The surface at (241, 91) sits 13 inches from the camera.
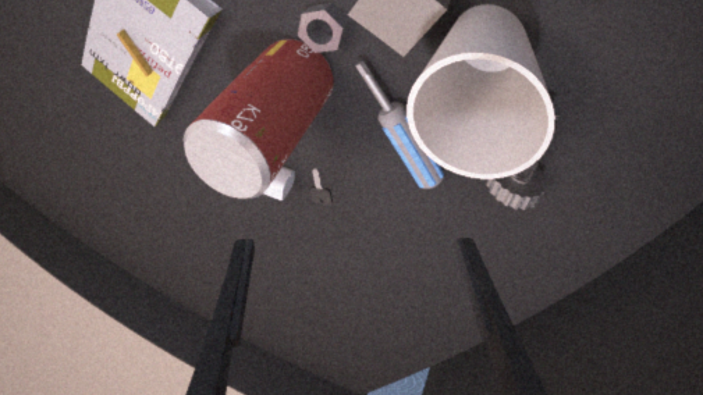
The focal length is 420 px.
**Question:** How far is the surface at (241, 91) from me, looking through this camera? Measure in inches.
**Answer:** The answer is 13 inches.

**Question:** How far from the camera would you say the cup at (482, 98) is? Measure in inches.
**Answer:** It's 13.1 inches away.

